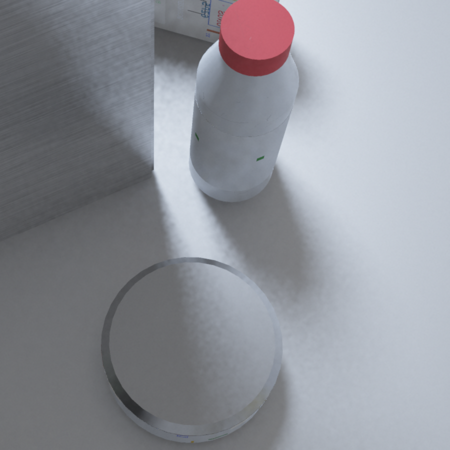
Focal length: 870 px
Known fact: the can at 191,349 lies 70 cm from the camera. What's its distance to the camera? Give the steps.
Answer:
Depth: about 70.0 cm (given)
Answer: 70.0 cm
